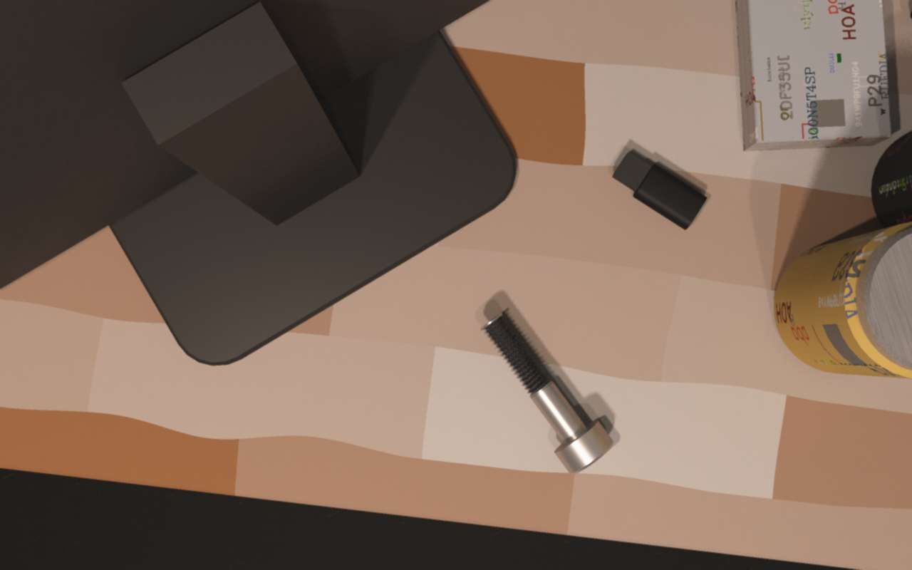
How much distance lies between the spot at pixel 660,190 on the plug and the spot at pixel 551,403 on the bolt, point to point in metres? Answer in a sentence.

The direct distance between the spot at pixel 660,190 on the plug and the spot at pixel 551,403 on the bolt works out to 0.135 meters.

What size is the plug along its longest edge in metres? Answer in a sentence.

The true length of the plug, not its pixel size, is 0.052 meters.

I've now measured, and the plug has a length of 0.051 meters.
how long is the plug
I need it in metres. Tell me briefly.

The longest visible dimension of the plug is 0.051 meters.

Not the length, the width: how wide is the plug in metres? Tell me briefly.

The plug measures 0.021 meters across.

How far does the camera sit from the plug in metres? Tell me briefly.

The camera is separated from the plug by 0.658 meters.

